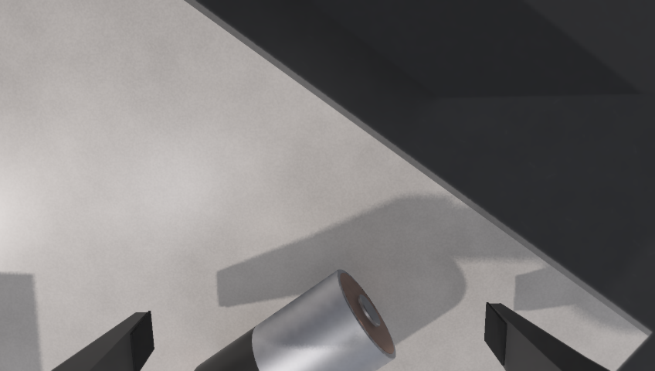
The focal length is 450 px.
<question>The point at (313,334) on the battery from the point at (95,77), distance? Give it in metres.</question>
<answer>0.111 m</answer>
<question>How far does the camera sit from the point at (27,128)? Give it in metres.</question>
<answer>0.154 m</answer>
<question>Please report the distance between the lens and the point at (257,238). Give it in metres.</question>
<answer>0.159 m</answer>
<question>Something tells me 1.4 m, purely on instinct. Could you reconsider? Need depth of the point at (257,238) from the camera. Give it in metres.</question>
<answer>0.159 m</answer>
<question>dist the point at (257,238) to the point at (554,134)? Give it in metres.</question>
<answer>0.844 m</answer>
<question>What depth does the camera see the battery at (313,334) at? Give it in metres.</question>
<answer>0.133 m</answer>
